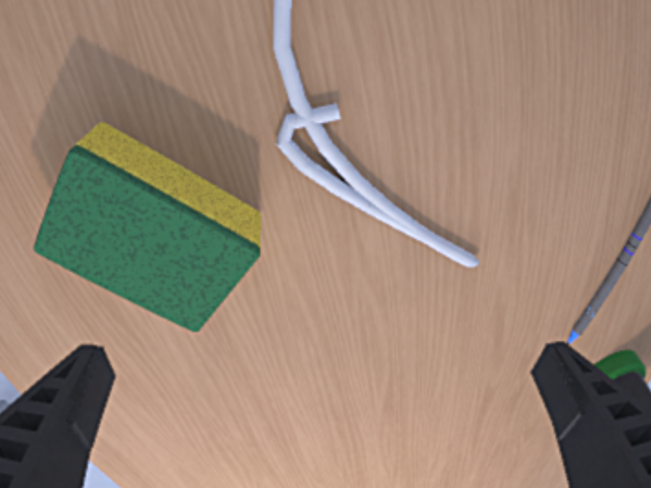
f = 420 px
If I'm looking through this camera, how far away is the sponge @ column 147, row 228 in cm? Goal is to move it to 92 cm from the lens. 15.6 centimeters
